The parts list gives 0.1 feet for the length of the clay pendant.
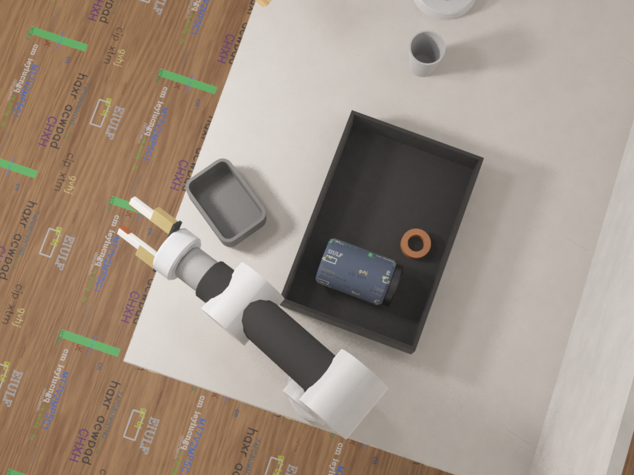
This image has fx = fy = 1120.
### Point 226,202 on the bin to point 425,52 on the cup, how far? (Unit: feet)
1.6

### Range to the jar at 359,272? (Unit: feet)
6.6

